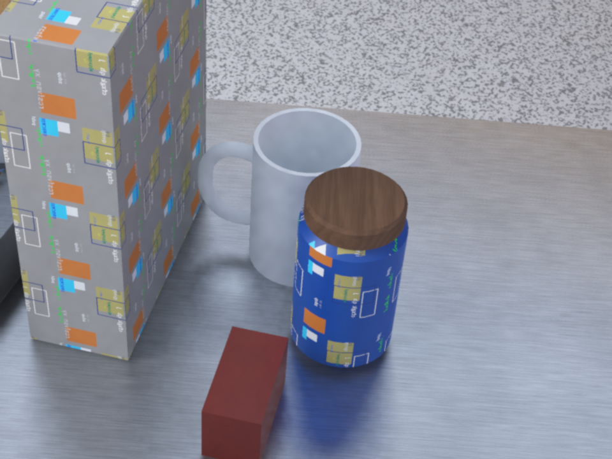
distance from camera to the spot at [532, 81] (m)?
About 1.998 m
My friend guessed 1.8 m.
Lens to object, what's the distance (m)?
About 1.998 m
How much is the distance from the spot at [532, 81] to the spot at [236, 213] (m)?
About 1.306 m
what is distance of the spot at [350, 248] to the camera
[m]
About 0.658 m
